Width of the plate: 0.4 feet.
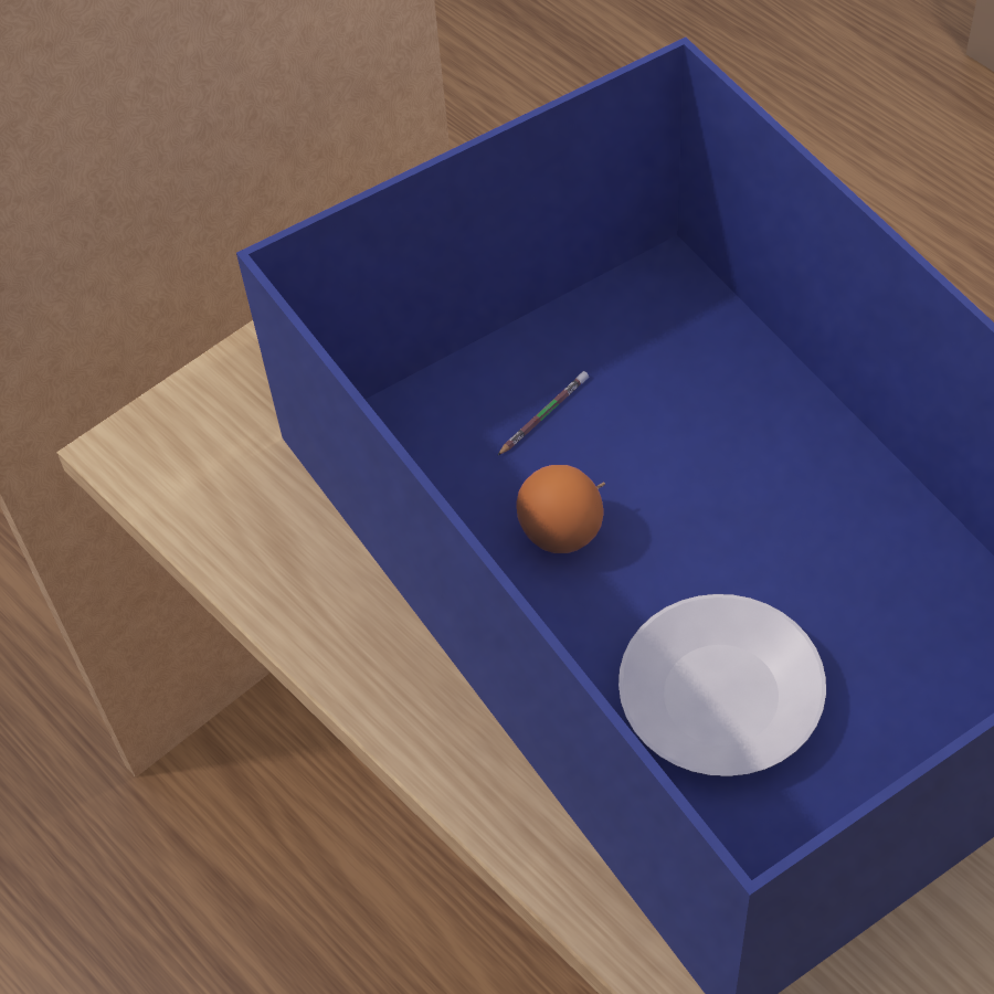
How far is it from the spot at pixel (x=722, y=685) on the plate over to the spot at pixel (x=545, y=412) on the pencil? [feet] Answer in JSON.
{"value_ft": 0.8}
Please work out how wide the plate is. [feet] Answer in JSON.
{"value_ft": 0.4}
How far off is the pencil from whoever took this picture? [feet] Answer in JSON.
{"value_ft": 4}
